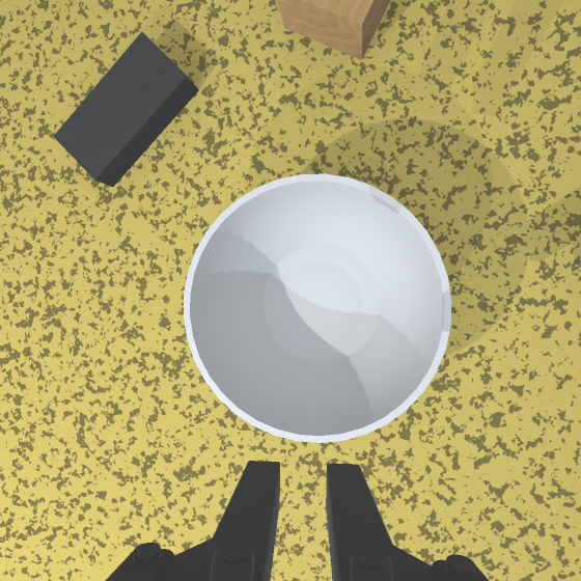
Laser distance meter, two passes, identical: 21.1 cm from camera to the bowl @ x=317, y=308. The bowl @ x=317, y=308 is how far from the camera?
21.1 cm

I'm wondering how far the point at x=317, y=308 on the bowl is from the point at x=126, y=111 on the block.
around 12.9 cm

